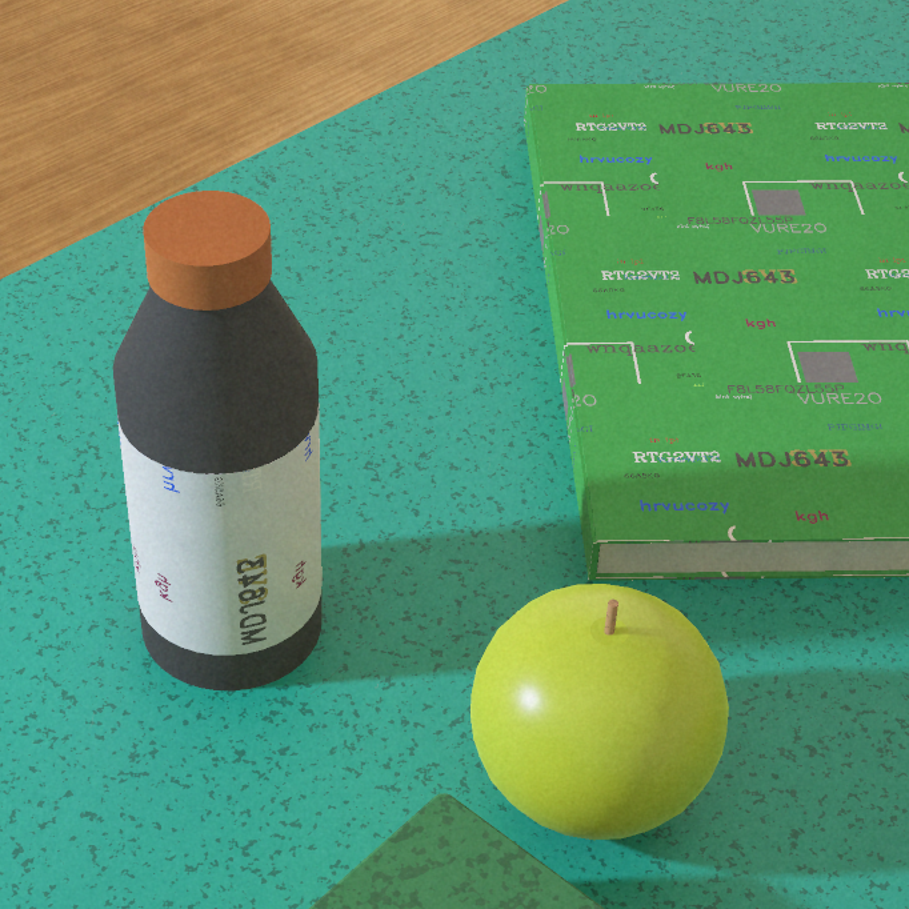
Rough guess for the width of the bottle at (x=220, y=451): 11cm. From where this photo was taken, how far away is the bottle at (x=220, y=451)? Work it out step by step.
True size ≈ 5.0 cm
Edge pixels: (120, 442), (319, 438)
Apparent size = √((319 − 120)² + (442 − 438)²) = 199 px
Focal length ≈ 1920 px
Depth = focal length × true size ÷ apparent size = 1920 × 5.0 ÷ 199 = 48.2 cm
